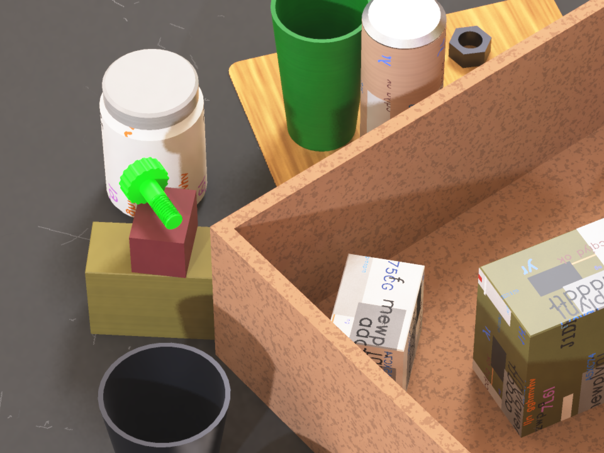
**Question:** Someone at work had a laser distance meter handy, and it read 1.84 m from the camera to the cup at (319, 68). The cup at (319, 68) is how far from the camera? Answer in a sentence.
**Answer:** The cup at (319, 68) has a depth from the camera of 1.84 m.

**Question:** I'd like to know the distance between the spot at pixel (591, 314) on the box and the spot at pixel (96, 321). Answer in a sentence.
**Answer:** As the crow flies, the spot at pixel (591, 314) on the box to the spot at pixel (96, 321) is 0.33 m.

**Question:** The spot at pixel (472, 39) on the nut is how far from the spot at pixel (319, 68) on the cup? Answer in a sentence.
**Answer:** In the real scene, the spot at pixel (319, 68) on the cup and the spot at pixel (472, 39) on the nut are separated by 0.18 m, point to point.

